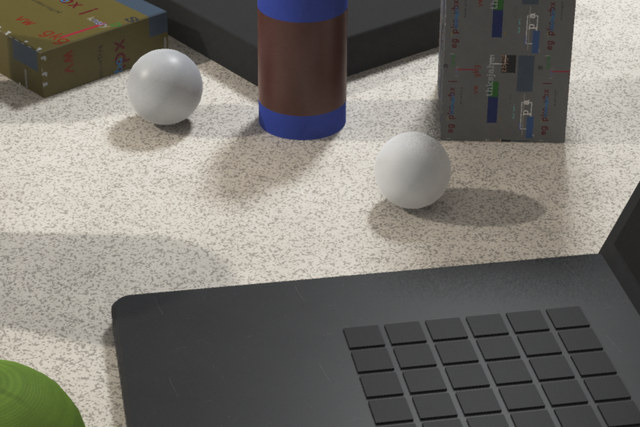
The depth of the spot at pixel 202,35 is 1.087 m.
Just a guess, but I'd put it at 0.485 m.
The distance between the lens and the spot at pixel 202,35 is 1.087 m.
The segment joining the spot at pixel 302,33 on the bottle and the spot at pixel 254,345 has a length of 0.231 m.
